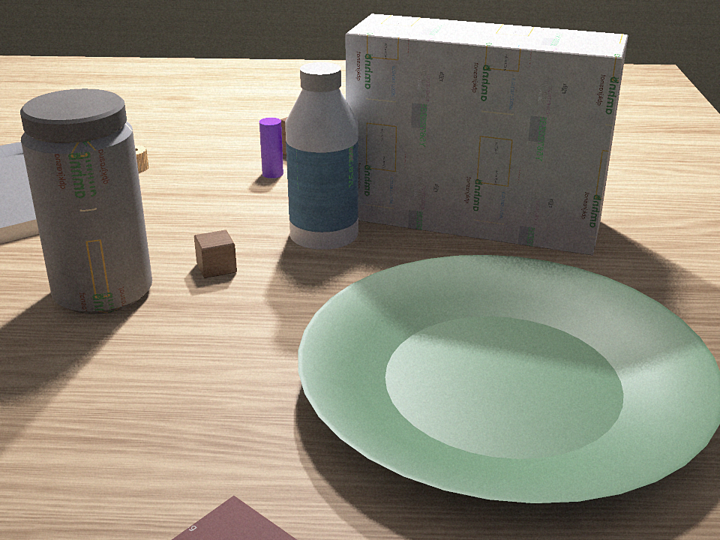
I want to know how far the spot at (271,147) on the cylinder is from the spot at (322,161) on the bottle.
I get 15.2 cm.
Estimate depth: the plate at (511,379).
It's 54.2 cm away.
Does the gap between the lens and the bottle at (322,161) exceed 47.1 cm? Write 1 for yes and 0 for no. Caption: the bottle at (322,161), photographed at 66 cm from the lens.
1
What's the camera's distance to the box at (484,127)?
It's 66.6 cm away.
